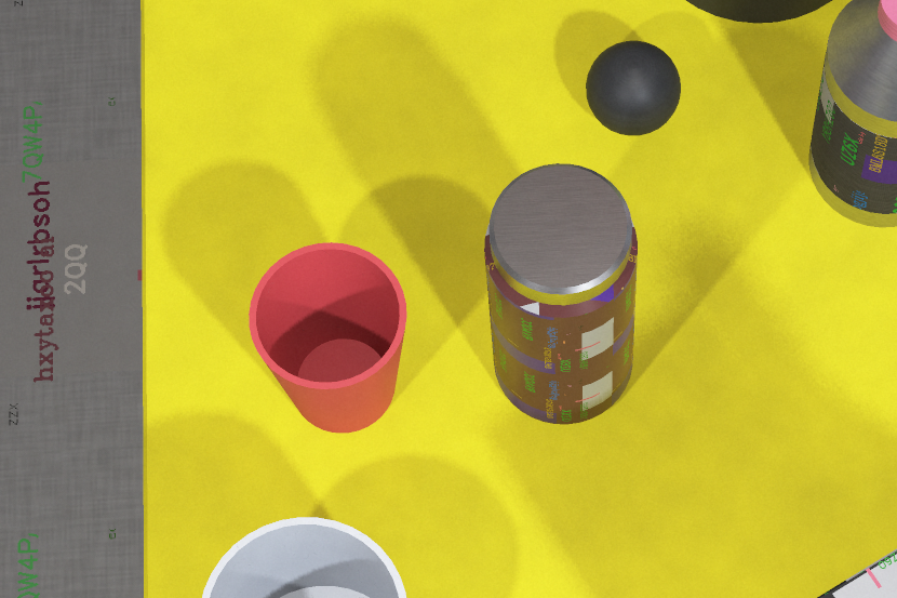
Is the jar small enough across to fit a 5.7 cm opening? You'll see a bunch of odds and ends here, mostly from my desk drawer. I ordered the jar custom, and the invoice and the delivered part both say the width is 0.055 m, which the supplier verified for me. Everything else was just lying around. yep
